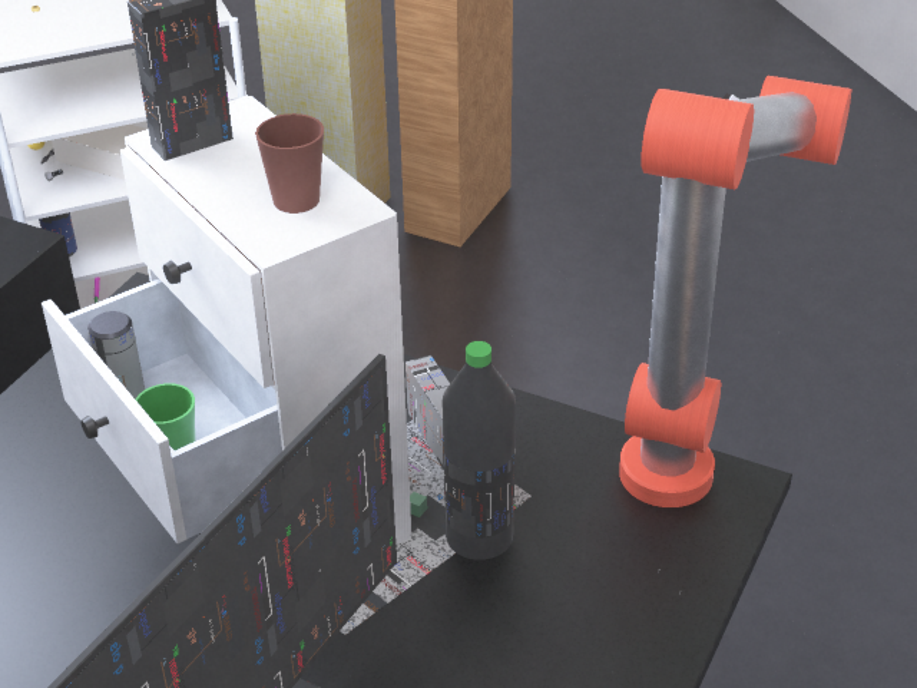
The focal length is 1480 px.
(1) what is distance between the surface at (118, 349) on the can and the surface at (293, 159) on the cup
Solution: 0.38 meters
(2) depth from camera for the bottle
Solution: 1.77 meters
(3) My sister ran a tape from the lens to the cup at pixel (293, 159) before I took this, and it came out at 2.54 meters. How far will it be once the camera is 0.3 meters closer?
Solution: 2.24 meters
